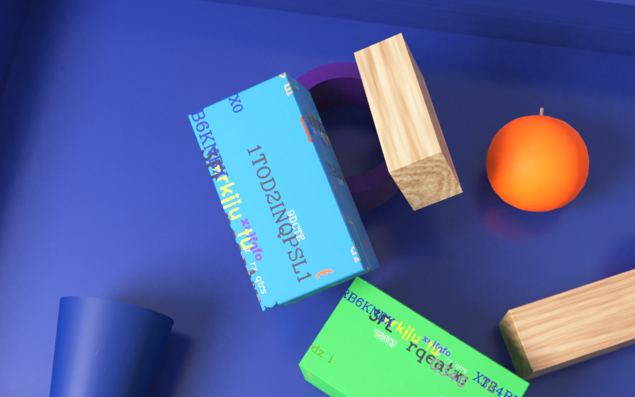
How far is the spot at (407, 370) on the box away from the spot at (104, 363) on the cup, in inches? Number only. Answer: 7.4
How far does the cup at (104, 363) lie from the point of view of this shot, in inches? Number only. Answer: 22.3
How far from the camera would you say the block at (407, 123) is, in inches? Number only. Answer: 21.9
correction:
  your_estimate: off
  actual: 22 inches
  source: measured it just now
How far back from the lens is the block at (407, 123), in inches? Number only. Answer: 22
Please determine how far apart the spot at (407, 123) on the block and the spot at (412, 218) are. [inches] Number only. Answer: 4.8
